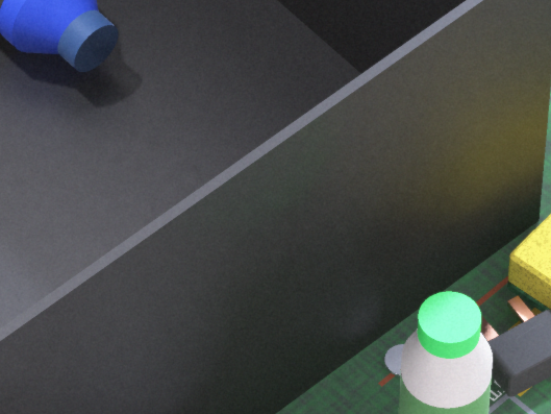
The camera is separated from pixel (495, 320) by 259 centimeters.
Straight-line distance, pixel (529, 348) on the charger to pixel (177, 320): 22 centimeters.
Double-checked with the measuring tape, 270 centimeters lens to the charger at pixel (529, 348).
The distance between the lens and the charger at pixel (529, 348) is 270 centimeters.
